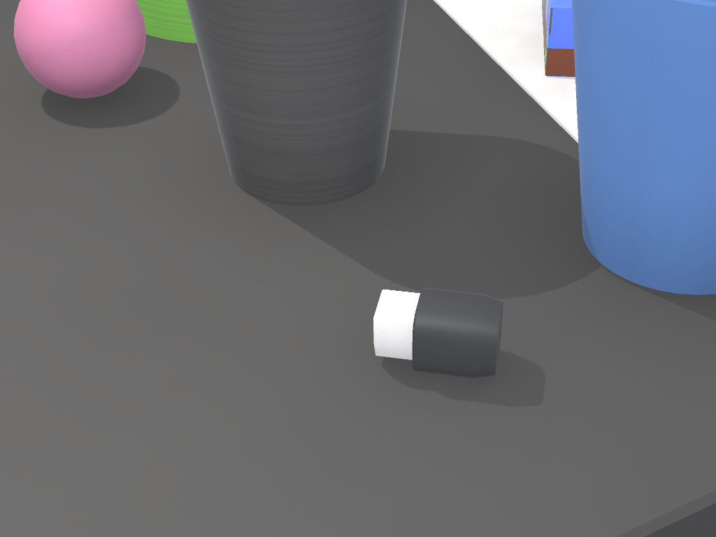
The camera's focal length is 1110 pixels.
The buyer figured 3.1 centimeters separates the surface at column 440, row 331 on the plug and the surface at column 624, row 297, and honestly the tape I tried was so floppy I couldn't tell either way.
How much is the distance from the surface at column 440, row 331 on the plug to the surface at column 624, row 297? About 6.9 centimeters.
